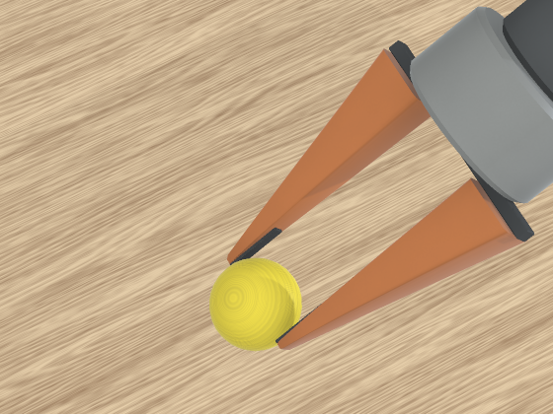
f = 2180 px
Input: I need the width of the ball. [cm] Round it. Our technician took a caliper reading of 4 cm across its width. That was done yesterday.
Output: 4 cm
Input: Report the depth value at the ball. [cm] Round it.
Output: 101 cm
